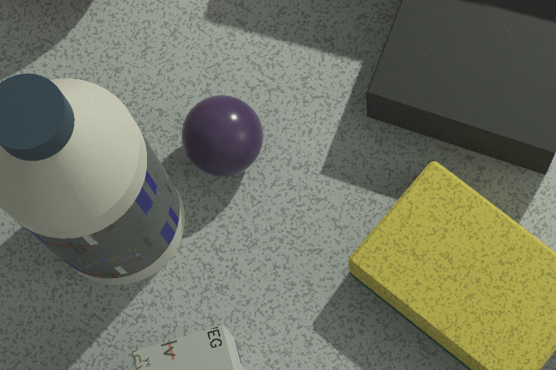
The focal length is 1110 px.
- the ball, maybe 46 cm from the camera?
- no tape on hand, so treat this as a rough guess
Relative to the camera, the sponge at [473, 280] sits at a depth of 52 cm.
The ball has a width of 3.9 cm.
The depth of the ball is 52.6 cm.
